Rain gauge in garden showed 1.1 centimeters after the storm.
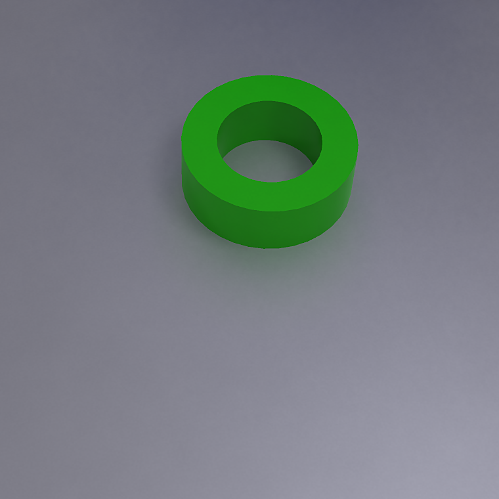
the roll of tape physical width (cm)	5
